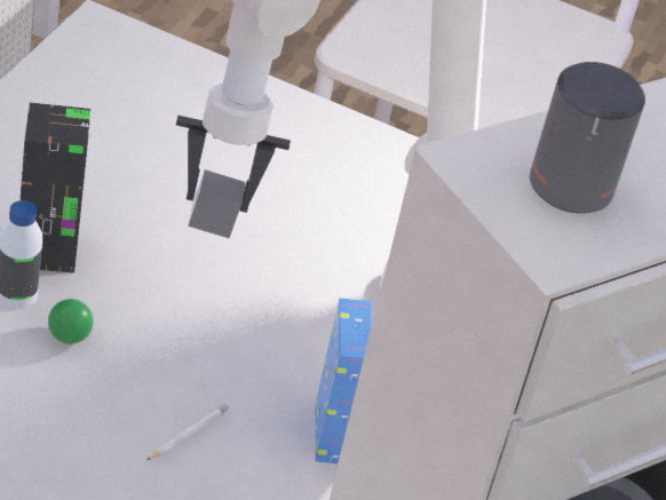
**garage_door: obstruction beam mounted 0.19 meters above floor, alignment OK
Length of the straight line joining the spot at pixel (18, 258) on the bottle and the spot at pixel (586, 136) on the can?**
approx. 0.85 meters

